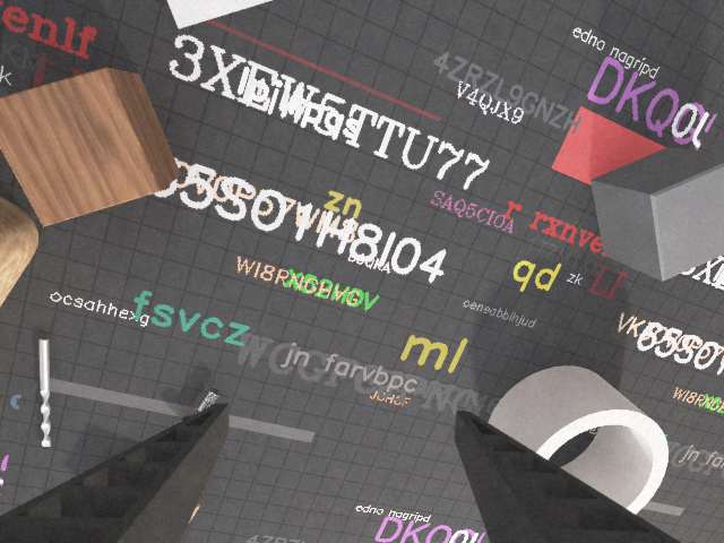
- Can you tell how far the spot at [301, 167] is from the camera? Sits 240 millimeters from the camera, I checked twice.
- 240 millimeters
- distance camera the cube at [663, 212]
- around 229 millimeters
